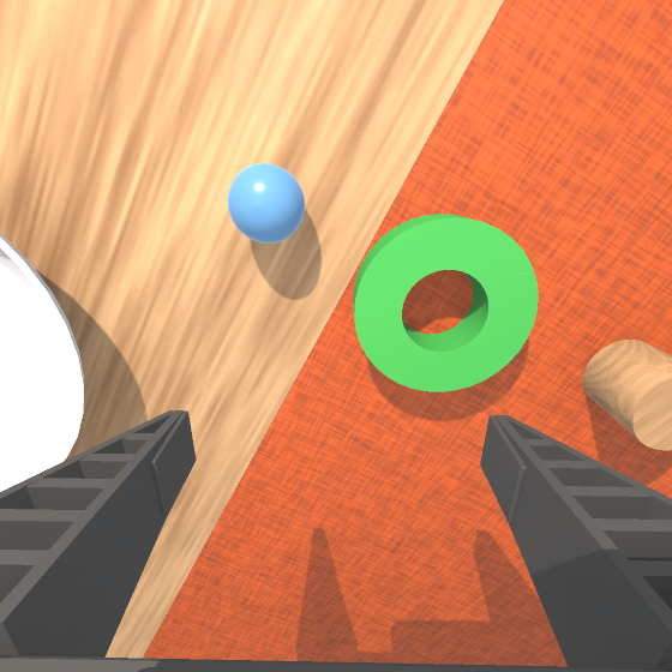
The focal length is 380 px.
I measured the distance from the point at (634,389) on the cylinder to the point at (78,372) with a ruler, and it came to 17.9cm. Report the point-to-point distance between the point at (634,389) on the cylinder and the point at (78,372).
17.9cm
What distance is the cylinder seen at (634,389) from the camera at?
12.3cm
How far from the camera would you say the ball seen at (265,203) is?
10.6cm
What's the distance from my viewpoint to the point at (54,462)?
13.9cm
